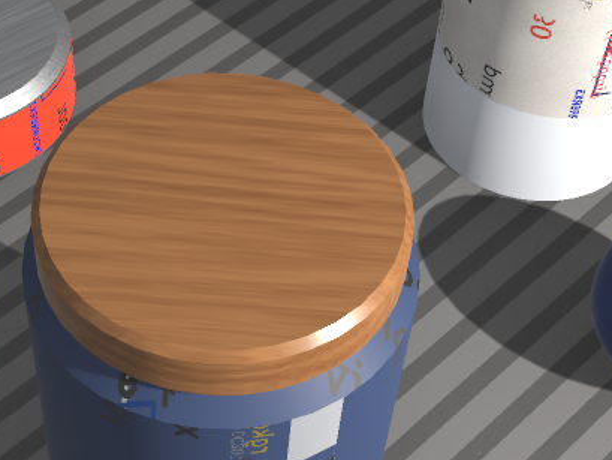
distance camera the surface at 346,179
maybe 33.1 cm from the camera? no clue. 29.7 cm
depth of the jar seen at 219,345 26.6 cm
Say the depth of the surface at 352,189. 29.5 cm
